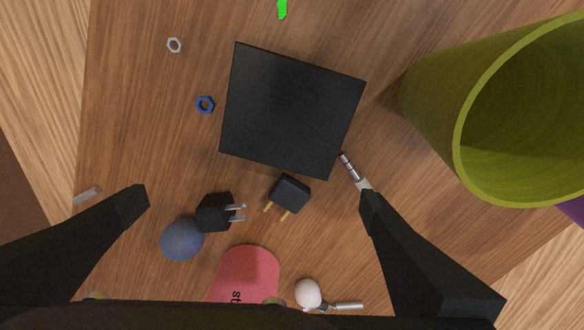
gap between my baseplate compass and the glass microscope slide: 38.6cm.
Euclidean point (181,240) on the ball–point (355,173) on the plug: 16.5cm
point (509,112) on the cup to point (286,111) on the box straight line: 14.1cm
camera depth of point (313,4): 15.9cm
